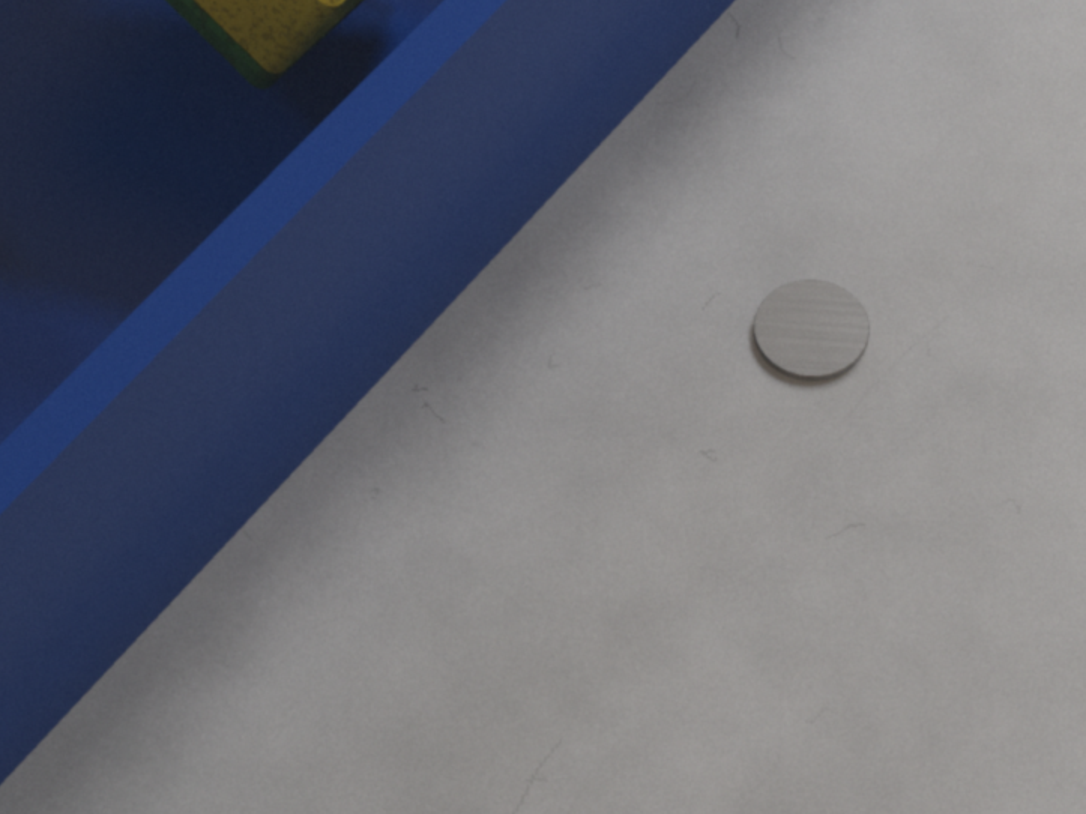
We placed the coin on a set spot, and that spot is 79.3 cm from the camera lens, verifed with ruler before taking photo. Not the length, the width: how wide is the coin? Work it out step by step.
Depth ≈ 79.3 cm (your figure)
Edges: (754, 330), (868, 330)
Size in the image = 868 − 754 = 114 px
Focal length ≈ 3370 px
True size = depth × size in the image / focal length = 79.3 × 114 / 3370 = 2.7 cm
